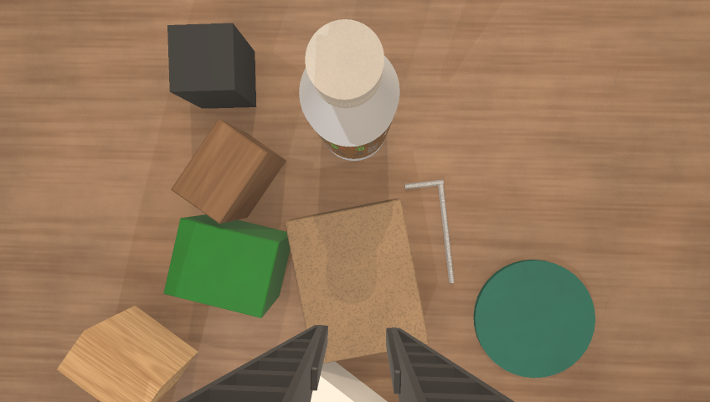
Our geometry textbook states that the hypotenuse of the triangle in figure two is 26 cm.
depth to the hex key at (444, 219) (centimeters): 25.3
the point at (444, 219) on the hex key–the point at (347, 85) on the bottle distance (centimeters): 15.9
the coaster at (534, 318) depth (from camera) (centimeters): 25.3
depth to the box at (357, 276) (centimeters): 22.7
